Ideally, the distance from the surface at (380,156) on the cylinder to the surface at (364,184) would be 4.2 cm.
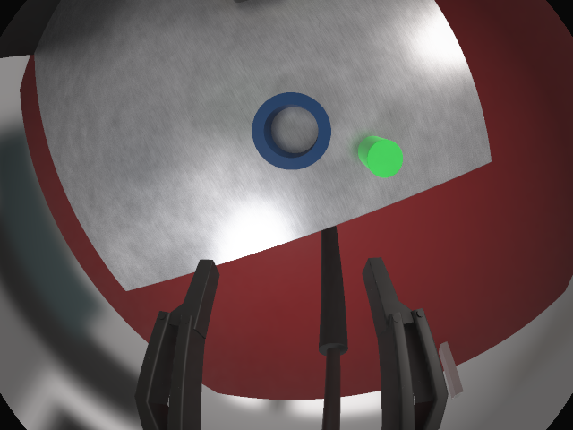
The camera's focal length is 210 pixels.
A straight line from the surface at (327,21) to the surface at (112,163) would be 55.7 cm long.
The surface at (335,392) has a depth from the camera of 37.8 cm.
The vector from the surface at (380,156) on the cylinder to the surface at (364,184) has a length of 9 cm.
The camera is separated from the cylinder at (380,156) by 24.9 cm.
